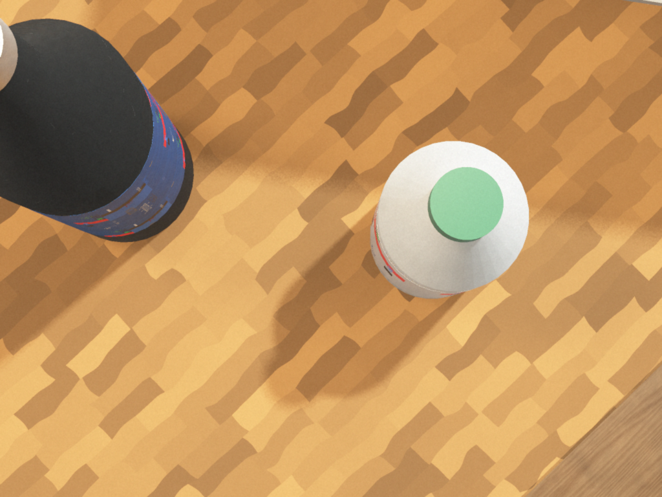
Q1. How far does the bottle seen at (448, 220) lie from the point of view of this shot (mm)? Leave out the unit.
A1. 484

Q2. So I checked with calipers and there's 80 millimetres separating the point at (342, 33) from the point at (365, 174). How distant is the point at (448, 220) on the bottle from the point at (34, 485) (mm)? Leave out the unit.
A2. 301

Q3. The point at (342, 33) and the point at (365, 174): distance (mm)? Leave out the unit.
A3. 80

